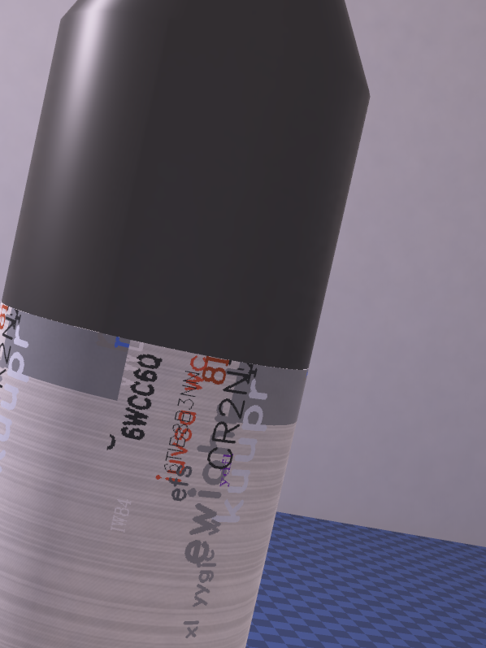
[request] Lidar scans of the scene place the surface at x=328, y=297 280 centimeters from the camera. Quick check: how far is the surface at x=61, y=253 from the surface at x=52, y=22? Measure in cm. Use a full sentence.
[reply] Measured in 3D, the distance from the surface at x=61, y=253 to the surface at x=52, y=22 is 246.1 centimeters.
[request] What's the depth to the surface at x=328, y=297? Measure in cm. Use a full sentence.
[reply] The range from the camera to the surface at x=328, y=297 is 280 centimeters.
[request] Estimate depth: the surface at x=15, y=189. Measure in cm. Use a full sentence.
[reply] The surface at x=15, y=189 is at a depth of 260 centimeters.
